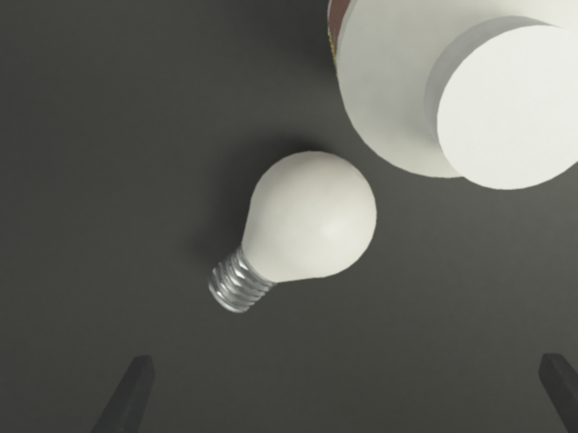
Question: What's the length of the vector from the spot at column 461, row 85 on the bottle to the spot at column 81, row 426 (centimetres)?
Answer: 33.8 centimetres

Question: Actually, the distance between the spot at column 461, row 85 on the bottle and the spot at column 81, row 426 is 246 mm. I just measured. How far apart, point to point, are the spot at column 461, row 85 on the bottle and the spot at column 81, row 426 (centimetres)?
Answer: 24.6 centimetres

